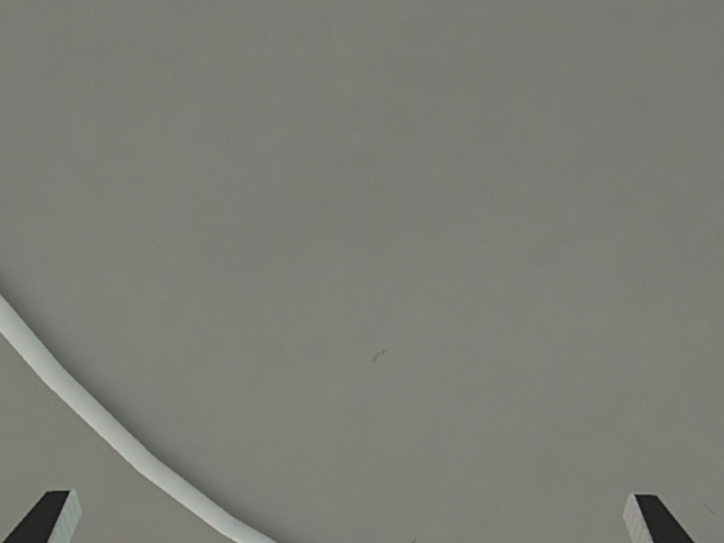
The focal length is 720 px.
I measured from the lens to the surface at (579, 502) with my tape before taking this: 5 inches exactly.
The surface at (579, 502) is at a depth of 5 inches.
